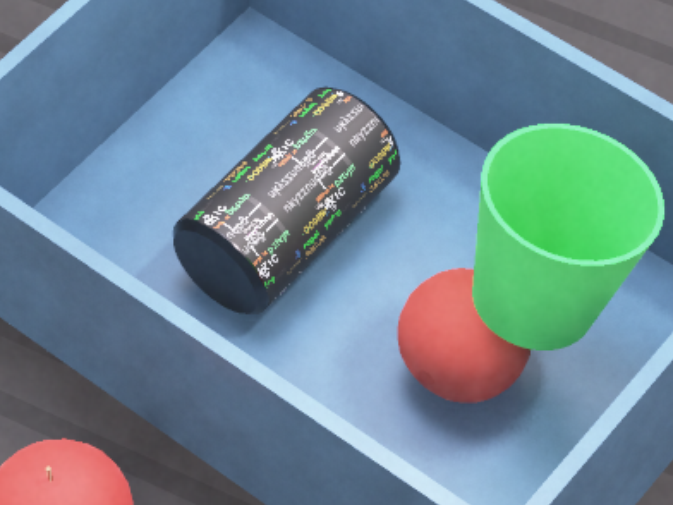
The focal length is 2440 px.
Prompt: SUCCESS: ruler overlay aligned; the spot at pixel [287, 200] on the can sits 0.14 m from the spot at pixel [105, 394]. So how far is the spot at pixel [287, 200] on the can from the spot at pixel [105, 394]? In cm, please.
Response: 14

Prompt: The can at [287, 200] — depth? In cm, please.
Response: 127.6

